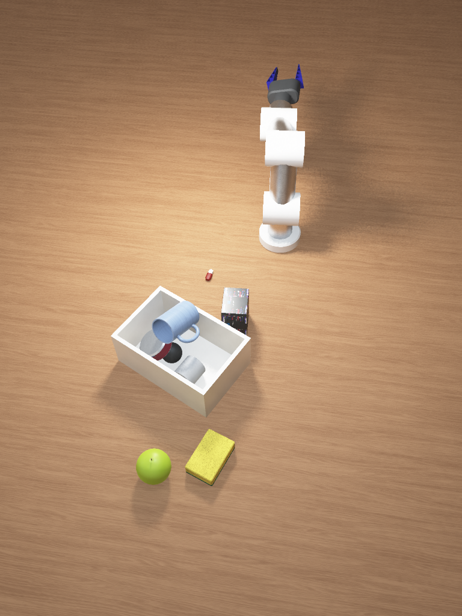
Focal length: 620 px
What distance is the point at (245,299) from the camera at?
Looks like 166 cm.
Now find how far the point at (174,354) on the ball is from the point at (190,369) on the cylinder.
About 7 cm, straight-line.
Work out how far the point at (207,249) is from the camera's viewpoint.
193 cm, roughly.
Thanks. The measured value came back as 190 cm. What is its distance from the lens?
Using the given value, 190 cm.
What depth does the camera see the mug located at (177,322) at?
It's 155 cm away.
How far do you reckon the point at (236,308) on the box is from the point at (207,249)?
It comes to 34 cm.
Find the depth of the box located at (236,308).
It's 162 cm away.
